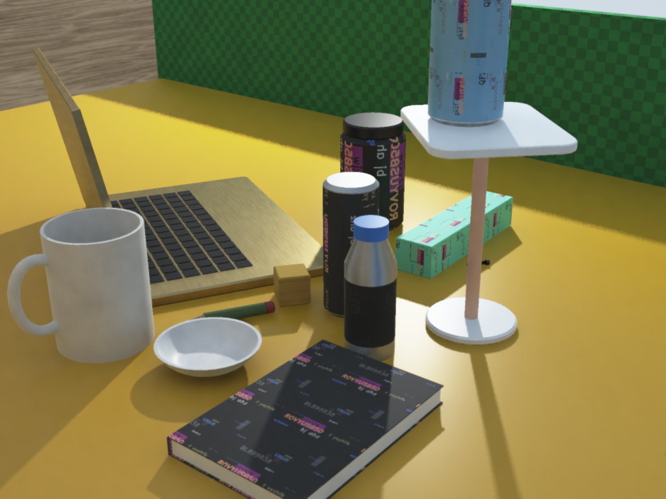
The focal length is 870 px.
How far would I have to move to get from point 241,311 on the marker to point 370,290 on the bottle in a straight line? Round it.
About 0.16 m
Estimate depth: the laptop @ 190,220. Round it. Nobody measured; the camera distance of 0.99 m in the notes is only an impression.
About 1.05 m
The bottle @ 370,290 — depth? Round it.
About 0.74 m
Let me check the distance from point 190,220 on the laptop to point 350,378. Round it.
About 0.41 m
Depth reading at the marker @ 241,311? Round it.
About 0.84 m
